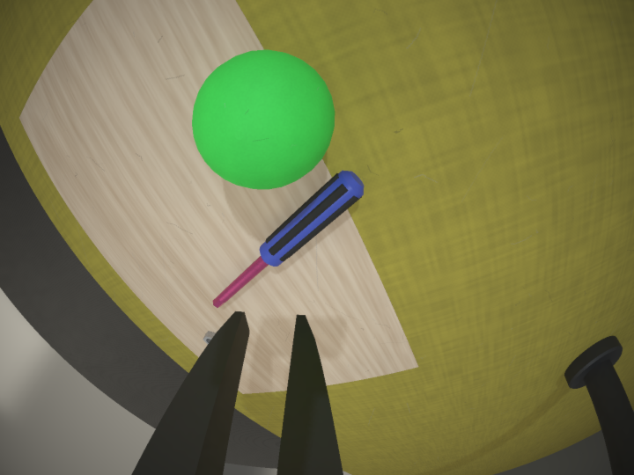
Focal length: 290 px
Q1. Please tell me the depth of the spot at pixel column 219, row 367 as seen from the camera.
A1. 91mm

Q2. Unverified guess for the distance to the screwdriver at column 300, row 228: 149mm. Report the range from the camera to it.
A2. 146mm

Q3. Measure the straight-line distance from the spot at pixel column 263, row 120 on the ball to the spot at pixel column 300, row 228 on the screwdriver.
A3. 72mm

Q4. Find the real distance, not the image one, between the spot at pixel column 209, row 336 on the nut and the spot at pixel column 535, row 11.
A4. 321mm

